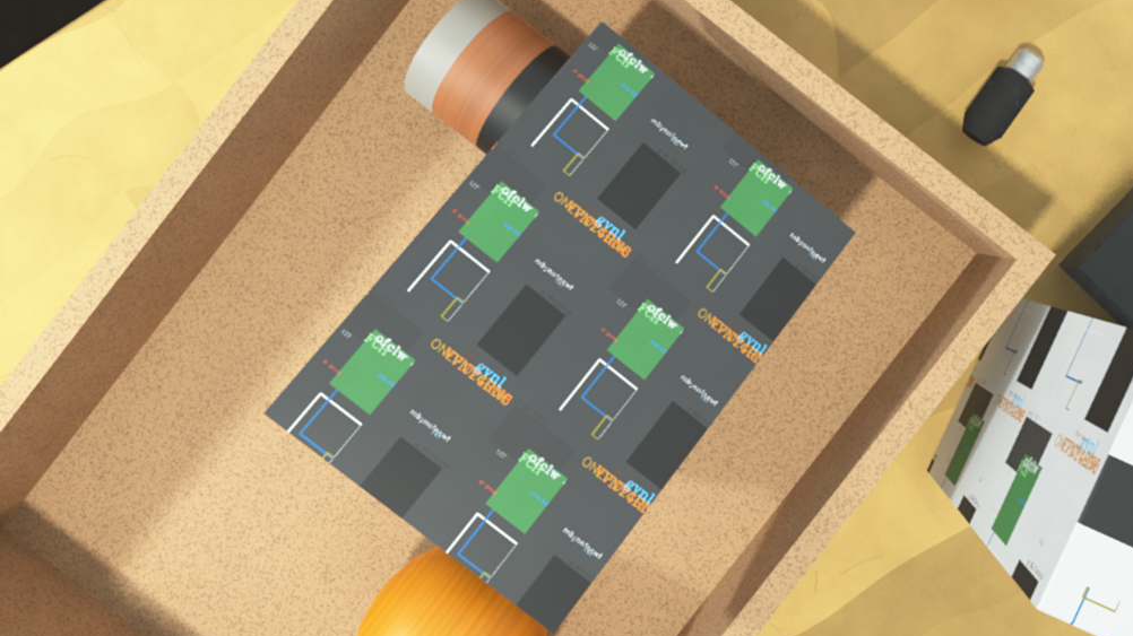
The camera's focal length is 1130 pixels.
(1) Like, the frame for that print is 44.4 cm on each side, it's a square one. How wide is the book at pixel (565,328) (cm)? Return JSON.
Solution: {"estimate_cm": 12.7}
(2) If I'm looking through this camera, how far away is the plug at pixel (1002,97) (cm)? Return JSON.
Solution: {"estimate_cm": 50.2}
